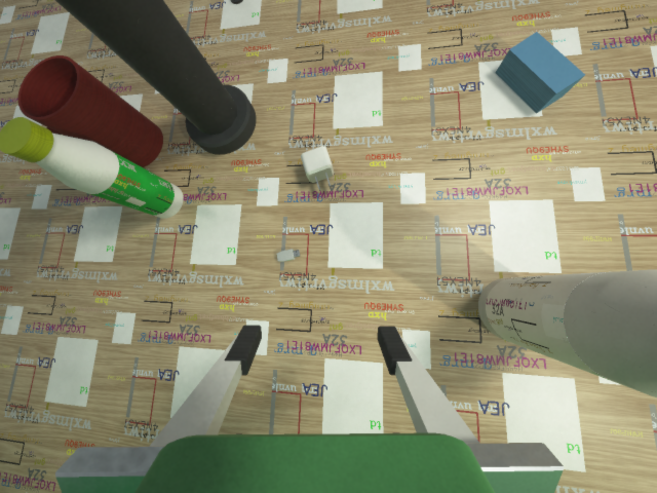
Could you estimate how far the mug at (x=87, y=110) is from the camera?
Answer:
24.4 cm
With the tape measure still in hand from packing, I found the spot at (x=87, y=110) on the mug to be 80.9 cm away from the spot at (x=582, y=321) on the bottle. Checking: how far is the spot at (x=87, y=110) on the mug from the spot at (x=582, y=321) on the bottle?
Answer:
80.9 cm
